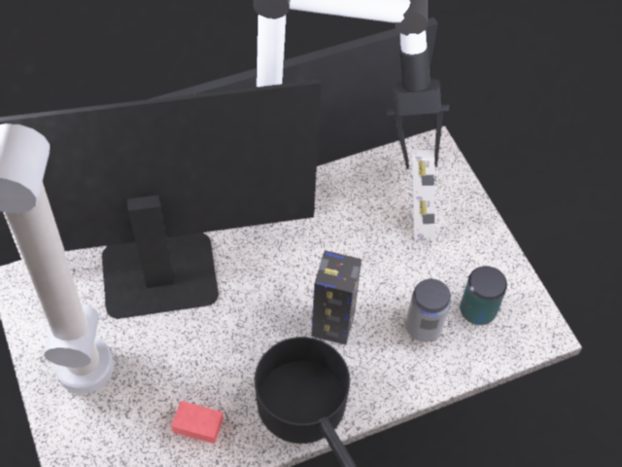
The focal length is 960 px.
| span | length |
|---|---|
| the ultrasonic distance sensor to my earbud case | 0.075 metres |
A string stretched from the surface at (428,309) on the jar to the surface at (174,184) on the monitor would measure 0.5 metres.
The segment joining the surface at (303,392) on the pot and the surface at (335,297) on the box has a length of 0.2 metres.
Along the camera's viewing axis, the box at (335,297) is 1.7 metres out.
